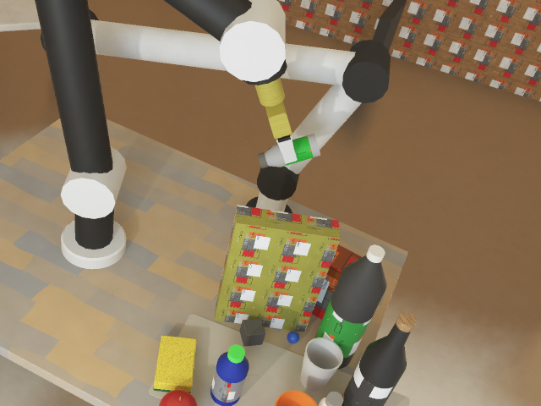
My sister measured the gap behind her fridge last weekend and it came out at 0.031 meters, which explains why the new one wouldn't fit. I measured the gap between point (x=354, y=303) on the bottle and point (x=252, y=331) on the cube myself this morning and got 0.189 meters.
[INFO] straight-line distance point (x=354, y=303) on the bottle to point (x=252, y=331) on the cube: 0.189 meters
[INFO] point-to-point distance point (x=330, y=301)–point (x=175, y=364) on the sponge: 0.257 meters
